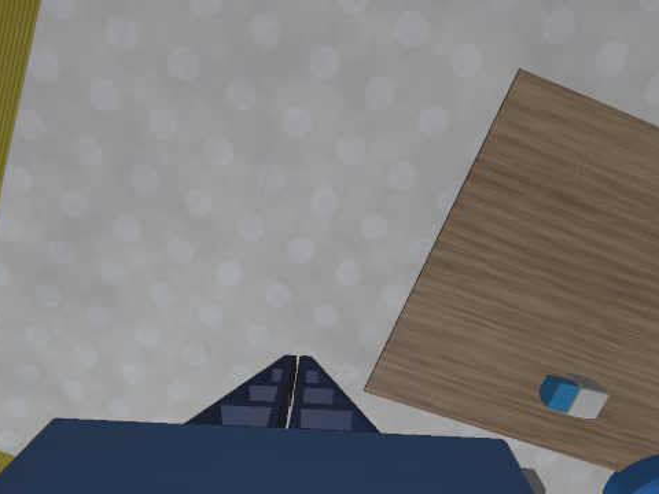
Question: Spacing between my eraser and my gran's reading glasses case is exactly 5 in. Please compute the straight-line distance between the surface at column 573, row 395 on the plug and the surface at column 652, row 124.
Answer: 7.5 in

